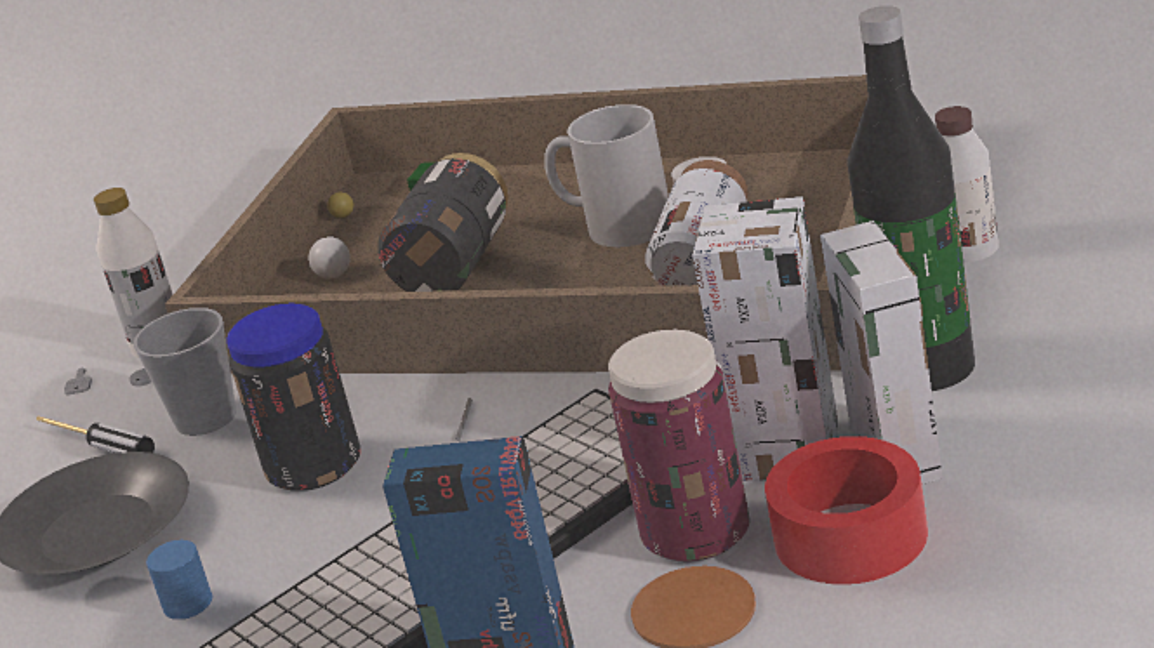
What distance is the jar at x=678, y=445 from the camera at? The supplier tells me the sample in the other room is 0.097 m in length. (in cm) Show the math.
Real size ≈ 16.3 cm
Opposite edges: (655, 333), (701, 560)
Apparent size = √((701 − 655)² + (560 − 333)²) = 232 px
Focal length ≈ 2000 px
Distance = focal length × real size / apparent size = 2000 × 16.3 / 232 = 140.5 cm
